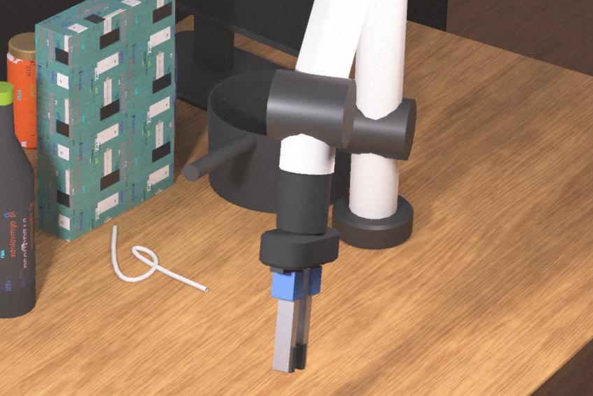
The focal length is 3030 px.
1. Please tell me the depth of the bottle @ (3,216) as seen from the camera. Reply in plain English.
The camera sees the bottle @ (3,216) at a depth of 12ft.
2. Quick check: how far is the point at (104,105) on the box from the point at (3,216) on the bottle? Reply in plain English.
The segment joining the point at (104,105) on the box and the point at (3,216) on the bottle has a length of 0.9ft.
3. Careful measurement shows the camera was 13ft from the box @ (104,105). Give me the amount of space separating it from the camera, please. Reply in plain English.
The distance from the camera to the box @ (104,105) is 13ft.
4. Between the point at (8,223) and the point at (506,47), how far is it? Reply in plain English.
Between the point at (506,47) and the point at (8,223), the distance is 9.2ft.
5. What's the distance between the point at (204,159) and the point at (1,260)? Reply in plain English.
In the real scene, the point at (204,159) and the point at (1,260) are separated by 1ft, point to point.
